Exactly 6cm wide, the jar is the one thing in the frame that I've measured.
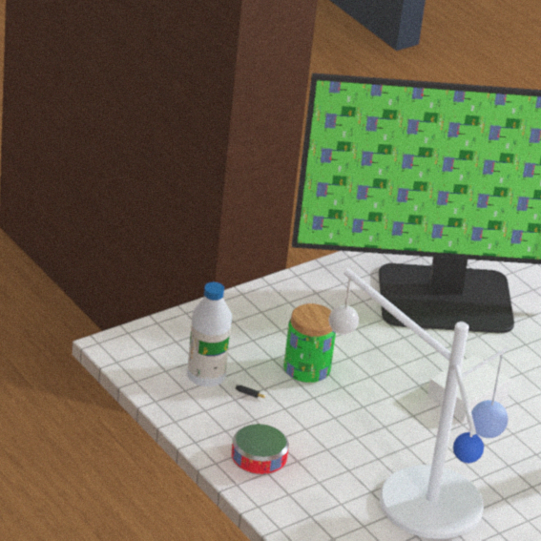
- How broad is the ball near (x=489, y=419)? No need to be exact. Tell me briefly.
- 4cm wide.
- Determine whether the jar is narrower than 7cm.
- Yes.
